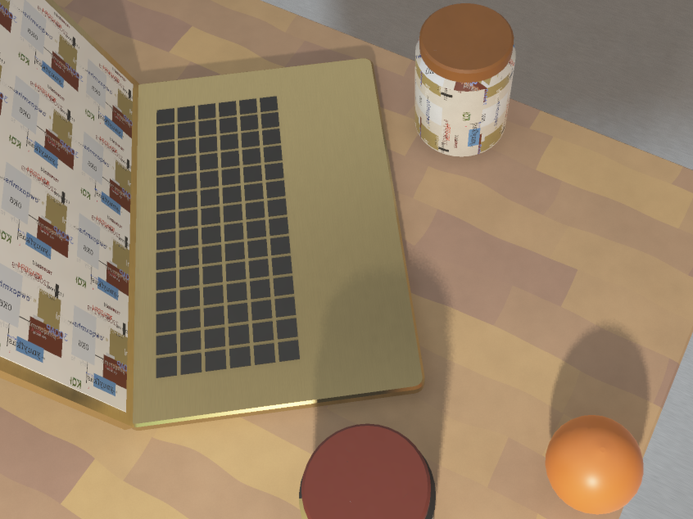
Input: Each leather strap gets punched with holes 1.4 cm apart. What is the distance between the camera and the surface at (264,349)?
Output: About 70.1 cm.
